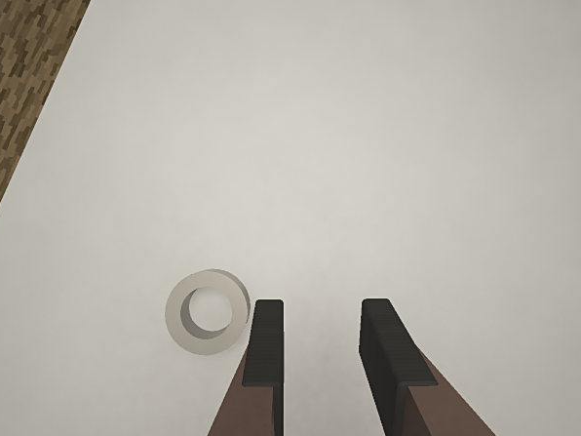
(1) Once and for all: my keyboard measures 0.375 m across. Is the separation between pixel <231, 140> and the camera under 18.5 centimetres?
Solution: no
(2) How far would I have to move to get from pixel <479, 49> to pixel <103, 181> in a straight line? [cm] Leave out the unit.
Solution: 28.6
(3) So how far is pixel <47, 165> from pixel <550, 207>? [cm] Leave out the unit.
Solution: 35.4
